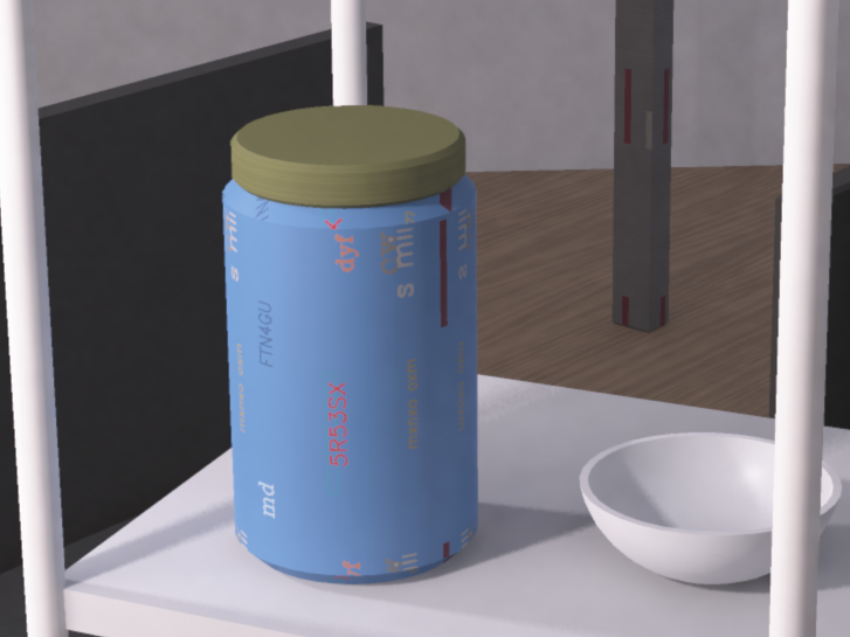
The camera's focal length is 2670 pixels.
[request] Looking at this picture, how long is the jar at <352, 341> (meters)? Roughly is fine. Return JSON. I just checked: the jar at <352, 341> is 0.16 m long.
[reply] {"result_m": 0.16}
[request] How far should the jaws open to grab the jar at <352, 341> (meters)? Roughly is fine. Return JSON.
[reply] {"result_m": 0.08}
